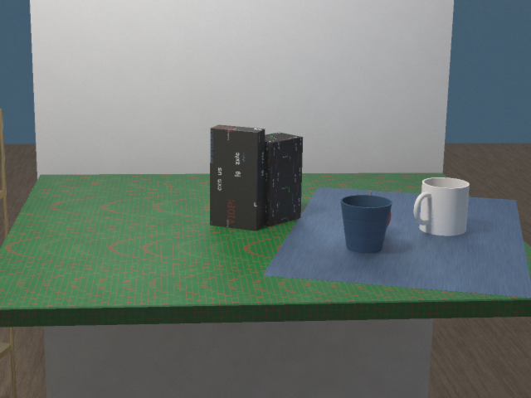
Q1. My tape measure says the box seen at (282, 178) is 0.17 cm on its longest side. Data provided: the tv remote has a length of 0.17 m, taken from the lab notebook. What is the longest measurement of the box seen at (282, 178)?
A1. Roughly 0.17 m. The 0.17 cm figure must have the wrong number or unit.

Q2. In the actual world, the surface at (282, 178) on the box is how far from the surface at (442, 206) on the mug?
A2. 0.3 m

